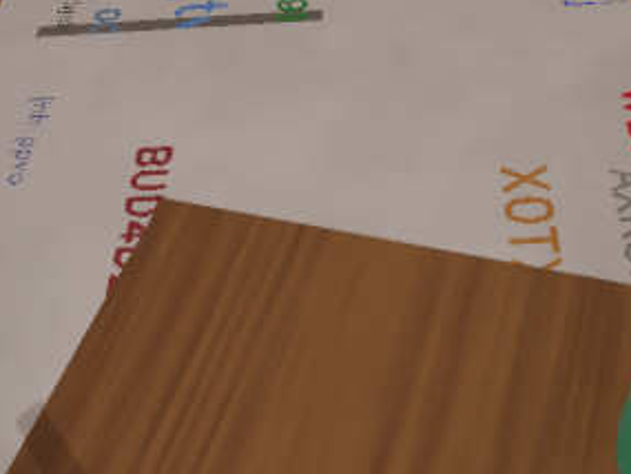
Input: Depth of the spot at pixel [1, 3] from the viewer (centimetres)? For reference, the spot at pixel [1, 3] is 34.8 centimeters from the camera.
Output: 34.8 centimeters
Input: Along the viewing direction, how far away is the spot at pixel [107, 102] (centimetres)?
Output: roughly 30.2 centimeters
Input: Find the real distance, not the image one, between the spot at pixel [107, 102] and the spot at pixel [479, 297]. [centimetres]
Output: roughly 15.5 centimeters
